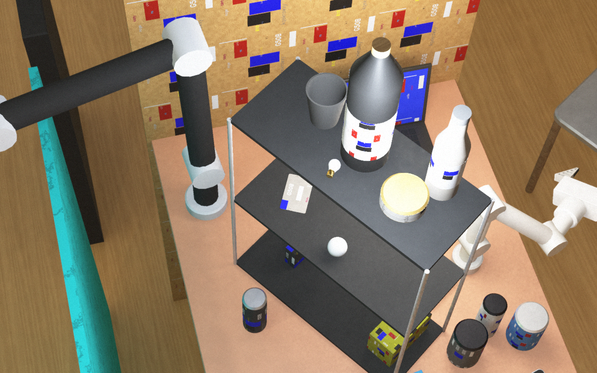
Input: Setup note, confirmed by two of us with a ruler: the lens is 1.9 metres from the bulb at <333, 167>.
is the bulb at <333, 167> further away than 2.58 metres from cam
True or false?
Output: false
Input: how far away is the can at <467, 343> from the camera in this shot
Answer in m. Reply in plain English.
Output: 2.28 metres.
